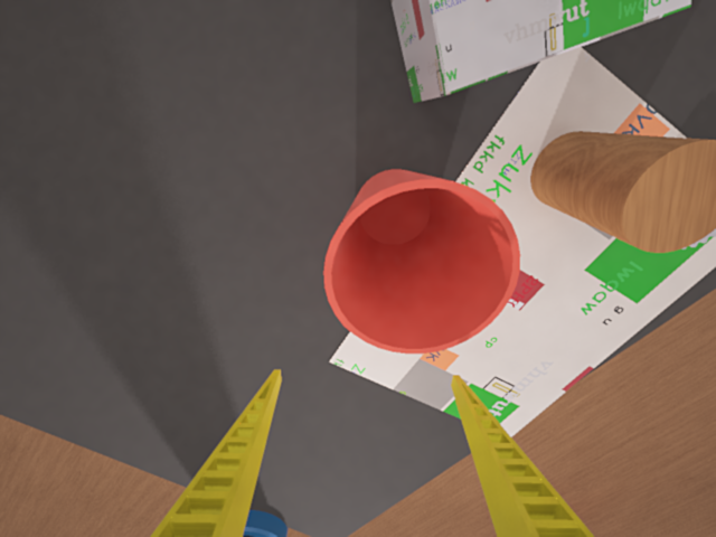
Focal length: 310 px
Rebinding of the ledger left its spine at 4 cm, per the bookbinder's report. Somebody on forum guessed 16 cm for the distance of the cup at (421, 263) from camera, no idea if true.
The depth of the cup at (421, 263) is 20 cm.
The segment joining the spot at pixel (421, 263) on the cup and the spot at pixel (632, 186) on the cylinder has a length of 11 cm.
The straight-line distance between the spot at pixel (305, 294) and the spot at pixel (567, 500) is 270 cm.
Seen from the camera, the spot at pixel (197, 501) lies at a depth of 9 cm.
